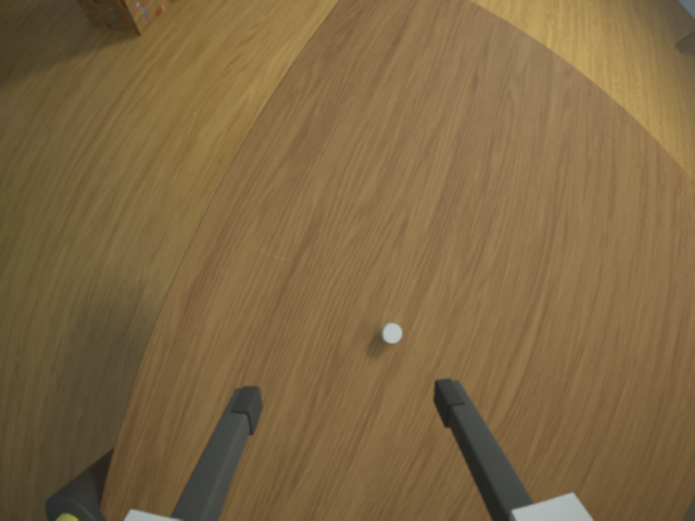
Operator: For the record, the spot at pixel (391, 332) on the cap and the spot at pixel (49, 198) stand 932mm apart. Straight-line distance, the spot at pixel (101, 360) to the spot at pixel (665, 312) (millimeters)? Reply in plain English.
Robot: The distance from the spot at pixel (101, 360) to the spot at pixel (665, 312) is 1052mm.
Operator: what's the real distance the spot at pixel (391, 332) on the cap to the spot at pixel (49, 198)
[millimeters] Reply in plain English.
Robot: Measured point to point, the spot at pixel (391, 332) on the cap and the spot at pixel (49, 198) are 932mm apart.
